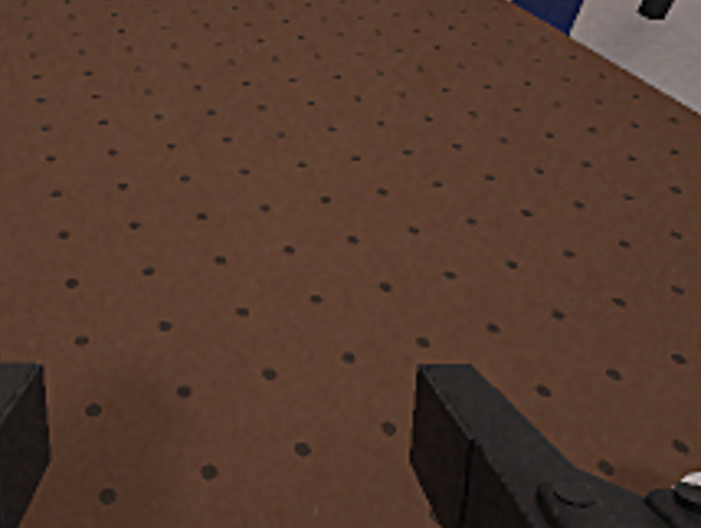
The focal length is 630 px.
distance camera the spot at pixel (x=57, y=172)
11.3 inches

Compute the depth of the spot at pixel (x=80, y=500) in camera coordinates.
6.8 inches

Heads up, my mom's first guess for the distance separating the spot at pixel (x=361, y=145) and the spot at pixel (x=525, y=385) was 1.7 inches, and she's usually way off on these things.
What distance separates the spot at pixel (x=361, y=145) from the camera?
14 inches

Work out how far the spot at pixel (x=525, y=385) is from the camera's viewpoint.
9.7 inches

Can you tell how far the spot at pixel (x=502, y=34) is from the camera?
20.4 inches

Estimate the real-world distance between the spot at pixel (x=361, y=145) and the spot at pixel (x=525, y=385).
6.5 inches

